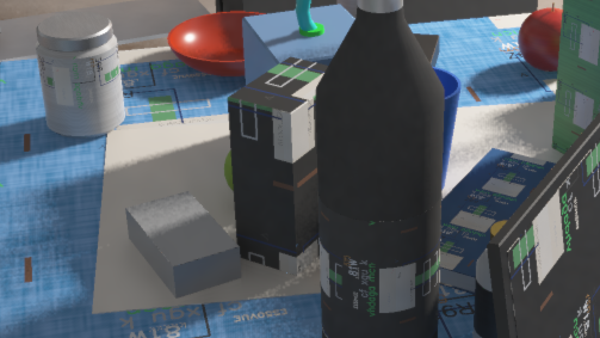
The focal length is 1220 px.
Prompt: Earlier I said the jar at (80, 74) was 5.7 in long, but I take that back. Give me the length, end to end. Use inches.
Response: 5 in

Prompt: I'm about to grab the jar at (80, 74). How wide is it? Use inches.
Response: 3 in

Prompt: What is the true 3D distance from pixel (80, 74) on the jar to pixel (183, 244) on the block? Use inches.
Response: 11.1 in

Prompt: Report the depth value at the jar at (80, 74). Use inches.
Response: 47.8 in

